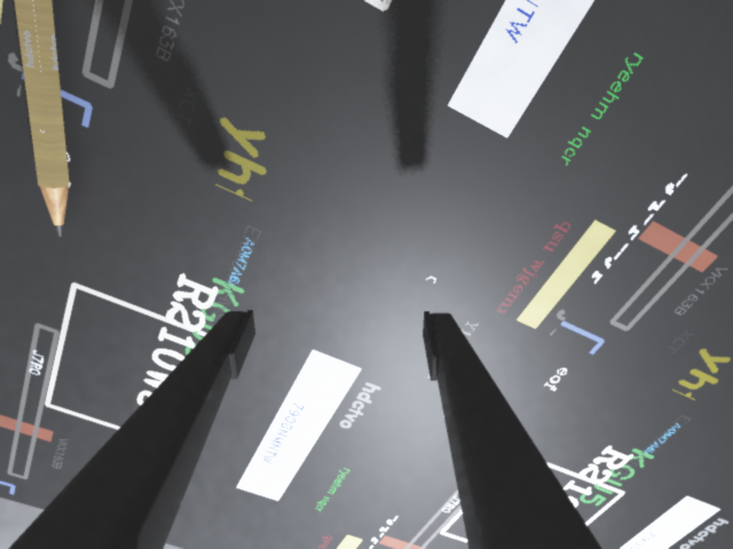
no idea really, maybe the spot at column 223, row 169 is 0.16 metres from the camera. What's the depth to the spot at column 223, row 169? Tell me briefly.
Somewhere near 0.172 metres.

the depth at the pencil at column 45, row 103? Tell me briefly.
Its depth is about 0.152 metres.

